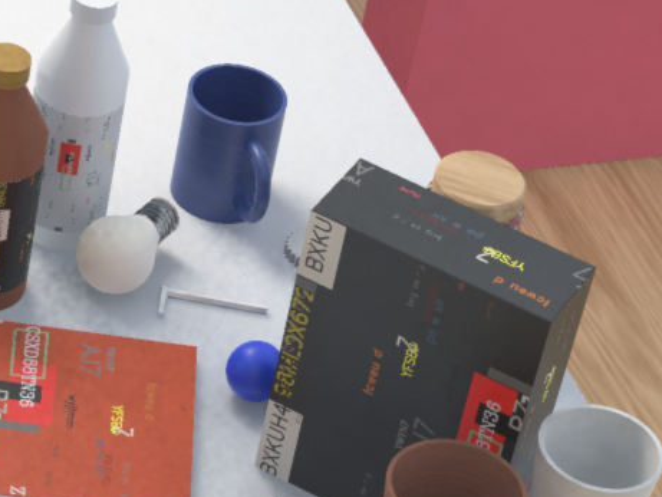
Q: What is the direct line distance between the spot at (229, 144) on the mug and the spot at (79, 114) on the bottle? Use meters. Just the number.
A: 0.12
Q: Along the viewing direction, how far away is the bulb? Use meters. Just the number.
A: 2.13
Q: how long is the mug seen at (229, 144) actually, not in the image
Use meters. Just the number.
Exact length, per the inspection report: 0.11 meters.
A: 0.11
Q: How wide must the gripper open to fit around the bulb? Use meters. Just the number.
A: 0.05
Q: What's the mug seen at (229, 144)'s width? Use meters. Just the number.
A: 0.07
